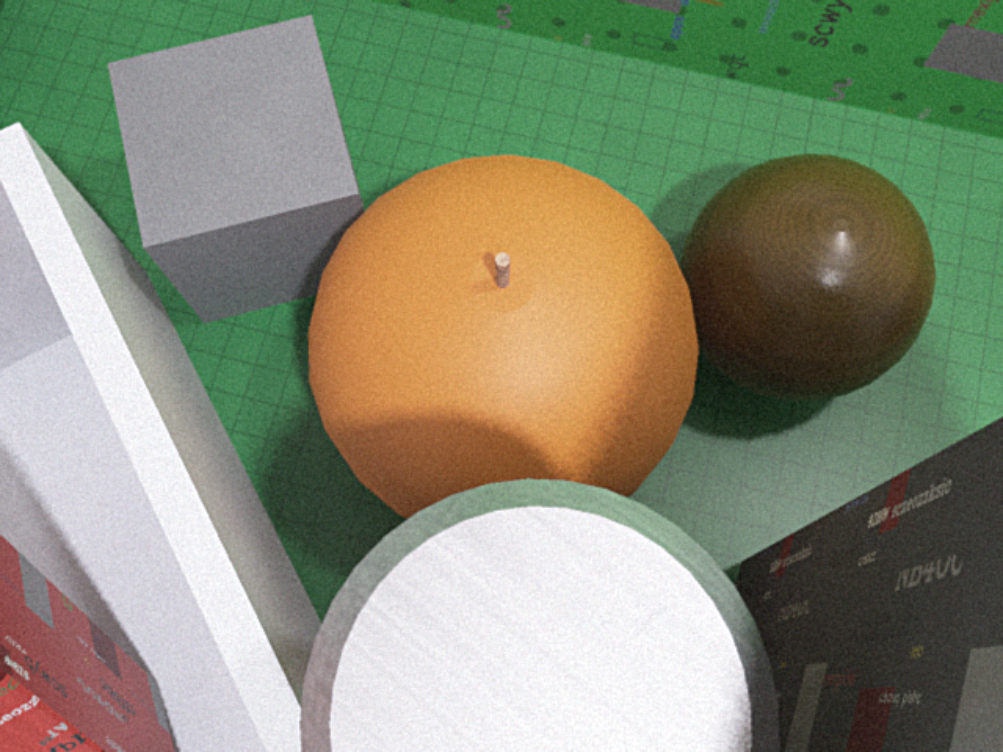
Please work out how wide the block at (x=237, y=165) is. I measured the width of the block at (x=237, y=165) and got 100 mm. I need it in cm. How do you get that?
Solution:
Real size = 10.0 cm (as stated)
There's nothing to calculate: the width is 10.0 cm.
